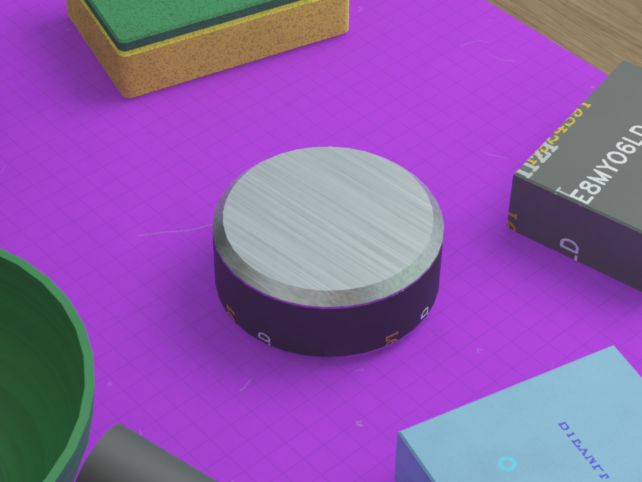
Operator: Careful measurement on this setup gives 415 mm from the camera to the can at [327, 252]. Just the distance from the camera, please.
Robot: The camera is 415 mm from the can at [327, 252].
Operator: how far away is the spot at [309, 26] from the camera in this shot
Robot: 516 mm.
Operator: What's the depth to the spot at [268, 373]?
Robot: The camera is 419 mm from the spot at [268, 373].
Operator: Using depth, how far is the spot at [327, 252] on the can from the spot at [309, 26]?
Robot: Straight line: 125 mm.
